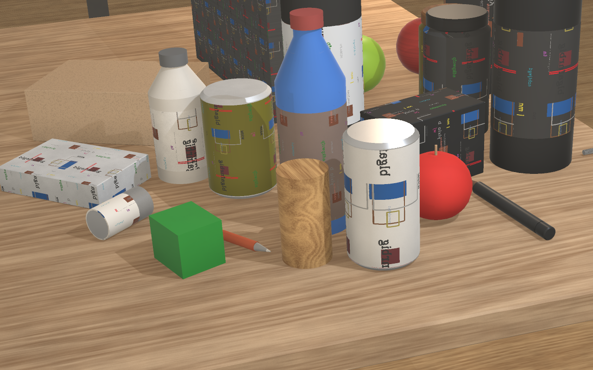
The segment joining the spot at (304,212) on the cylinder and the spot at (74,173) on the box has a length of 30.3 cm.
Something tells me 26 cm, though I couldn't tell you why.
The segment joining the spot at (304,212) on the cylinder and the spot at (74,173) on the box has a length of 30.3 cm.
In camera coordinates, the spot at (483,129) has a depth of 101.2 cm.
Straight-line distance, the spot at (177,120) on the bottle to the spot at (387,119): 26.5 cm.
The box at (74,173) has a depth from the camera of 102.2 cm.
